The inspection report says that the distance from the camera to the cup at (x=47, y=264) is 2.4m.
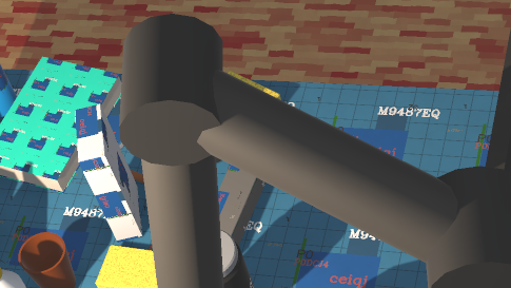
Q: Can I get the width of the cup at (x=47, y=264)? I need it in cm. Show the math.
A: Depth ≈ 240.0 cm (your figure)
Edges: (28, 238), (73, 287)
Span in the image = √((73 − 28)² + (287 − 238)²) = 67 px
Focal length ≈ 1490 px
Actual span = depth × span in the image ÷ focal length = 240.0 × 67 ÷ 1490 = 10.8 cm
